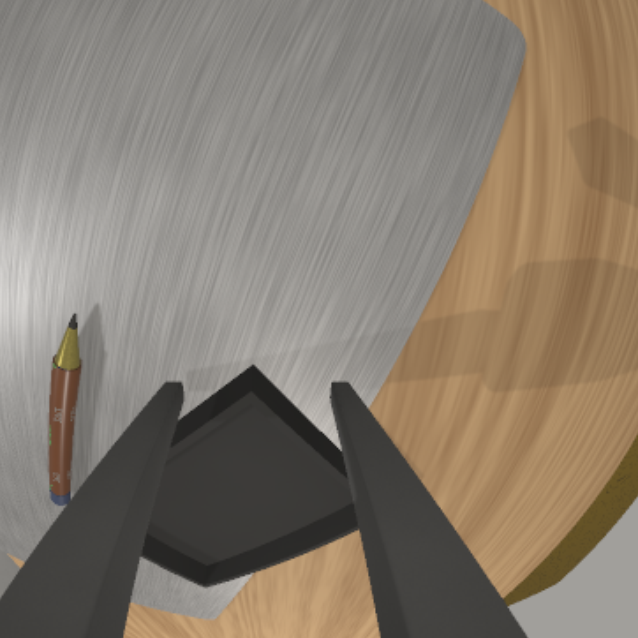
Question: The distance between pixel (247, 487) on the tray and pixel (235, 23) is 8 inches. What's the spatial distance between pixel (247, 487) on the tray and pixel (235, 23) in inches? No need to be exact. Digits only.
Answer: 8

